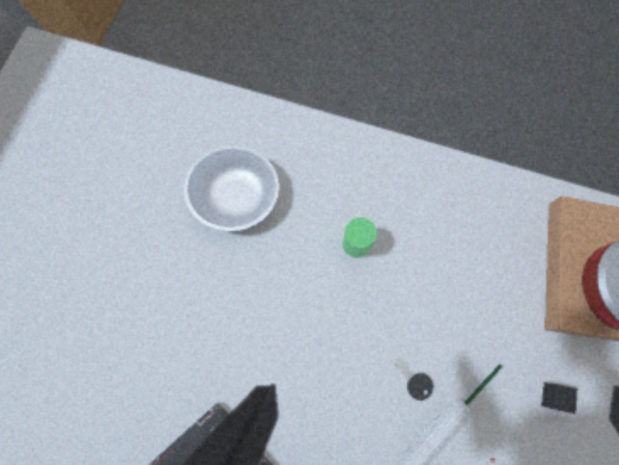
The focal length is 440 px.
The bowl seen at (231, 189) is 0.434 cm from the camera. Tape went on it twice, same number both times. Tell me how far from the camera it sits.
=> It looks closer to 0.434 meters, so I'd double-check that 0.434 cm.
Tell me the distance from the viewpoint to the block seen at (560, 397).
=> About 0.355 meters.
